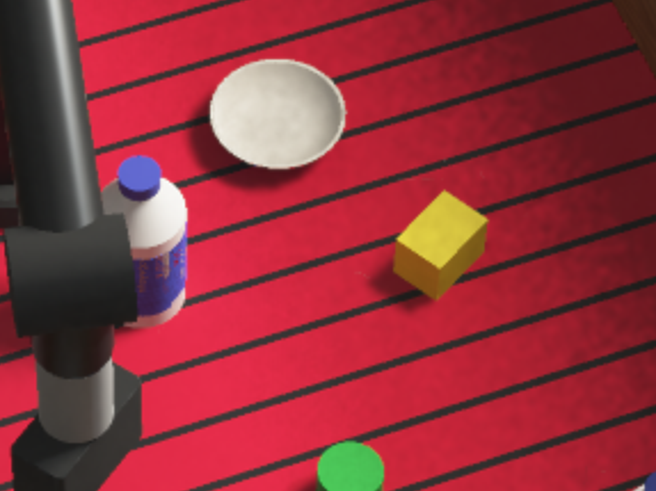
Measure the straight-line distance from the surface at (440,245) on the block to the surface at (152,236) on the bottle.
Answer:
Estimated: 0.22 meters.
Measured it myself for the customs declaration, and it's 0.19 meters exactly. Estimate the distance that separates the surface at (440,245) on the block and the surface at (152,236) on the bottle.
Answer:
It's 0.19 meters, as stated.
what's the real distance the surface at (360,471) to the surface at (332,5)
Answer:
0.38 meters
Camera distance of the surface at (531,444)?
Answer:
The camera is 2.11 meters from the surface at (531,444).
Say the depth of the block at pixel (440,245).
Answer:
2.14 meters from the camera.
